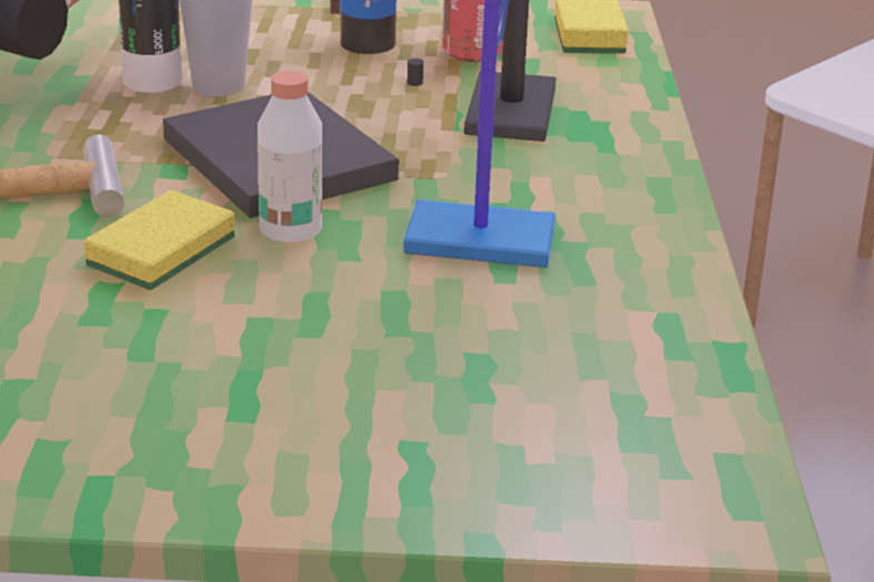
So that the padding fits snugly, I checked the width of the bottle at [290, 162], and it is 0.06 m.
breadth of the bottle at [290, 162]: 0.06 m
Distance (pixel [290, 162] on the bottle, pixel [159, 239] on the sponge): 0.14 m
